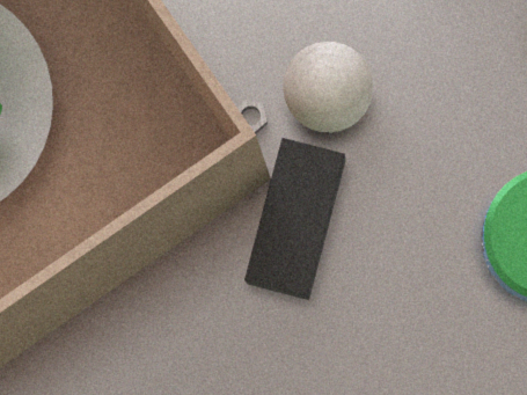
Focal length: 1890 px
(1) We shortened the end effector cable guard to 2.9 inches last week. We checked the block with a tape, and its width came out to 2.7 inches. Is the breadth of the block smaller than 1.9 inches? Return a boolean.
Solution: False
